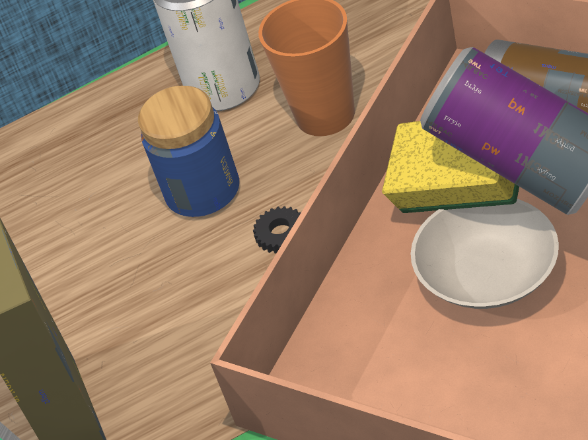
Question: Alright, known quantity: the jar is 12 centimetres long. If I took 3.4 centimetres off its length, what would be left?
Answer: 8.6 centimetres.

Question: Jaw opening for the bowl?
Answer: Approx. 11.5 centimetres.

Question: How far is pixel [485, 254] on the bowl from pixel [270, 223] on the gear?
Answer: Approx. 19.2 centimetres.

